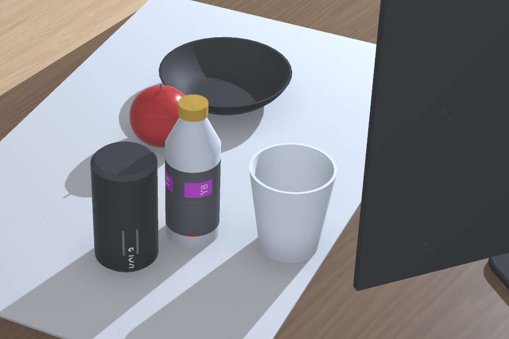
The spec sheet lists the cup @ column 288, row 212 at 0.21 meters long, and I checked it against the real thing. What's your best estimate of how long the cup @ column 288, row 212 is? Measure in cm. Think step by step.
True span ≈ 21.0 cm (given)
There's nothing to calculate: the length is 21.0 cm.
